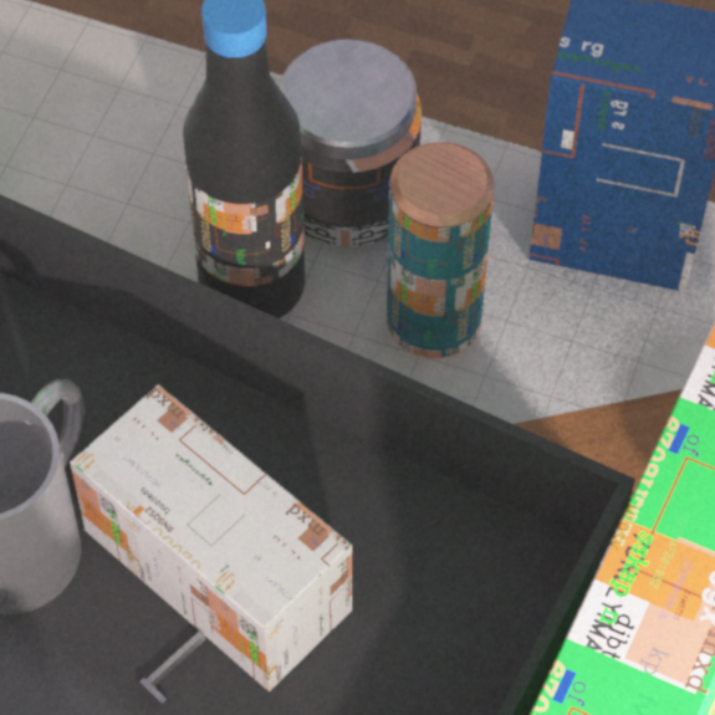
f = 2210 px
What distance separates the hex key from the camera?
1.107m
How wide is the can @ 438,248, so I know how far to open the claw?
0.052m
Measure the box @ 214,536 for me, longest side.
0.151m
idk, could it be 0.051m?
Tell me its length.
0.151m
